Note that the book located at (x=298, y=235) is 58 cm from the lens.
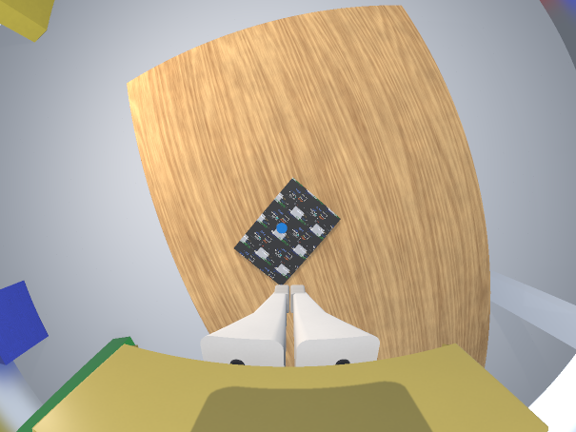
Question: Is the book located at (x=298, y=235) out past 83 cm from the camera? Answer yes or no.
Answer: No

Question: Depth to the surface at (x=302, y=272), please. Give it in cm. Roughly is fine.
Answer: ~61 cm

